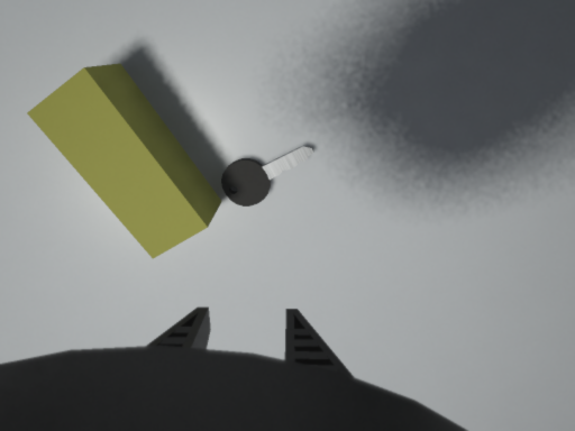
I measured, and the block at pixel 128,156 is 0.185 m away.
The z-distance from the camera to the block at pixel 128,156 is 0.185 m.
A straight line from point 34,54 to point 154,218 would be 0.109 m long.
